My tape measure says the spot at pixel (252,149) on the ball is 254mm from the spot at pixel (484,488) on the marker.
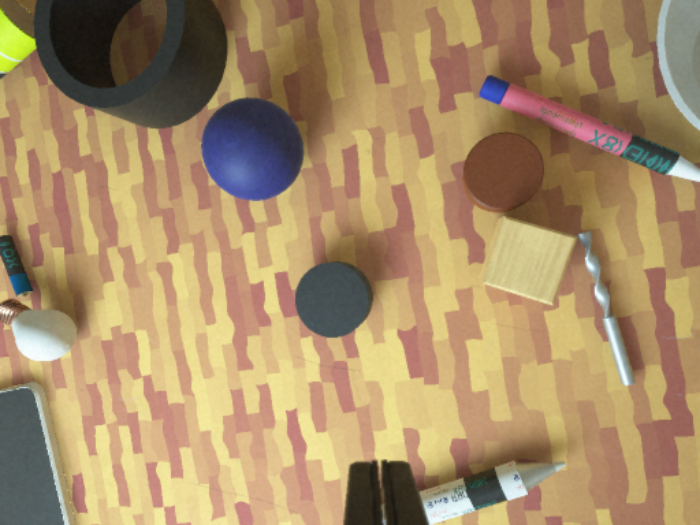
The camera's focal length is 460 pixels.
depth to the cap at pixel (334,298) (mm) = 306
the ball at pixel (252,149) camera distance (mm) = 268
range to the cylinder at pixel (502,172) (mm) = 272
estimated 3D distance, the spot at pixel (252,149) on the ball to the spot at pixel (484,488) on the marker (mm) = 254
